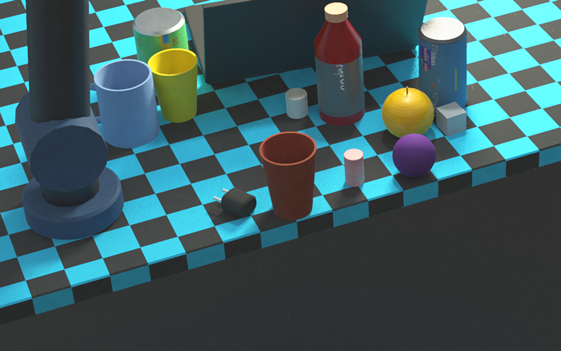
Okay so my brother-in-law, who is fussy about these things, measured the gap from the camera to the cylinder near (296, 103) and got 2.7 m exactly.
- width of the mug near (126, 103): 0.1 m
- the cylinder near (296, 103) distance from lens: 2.7 m
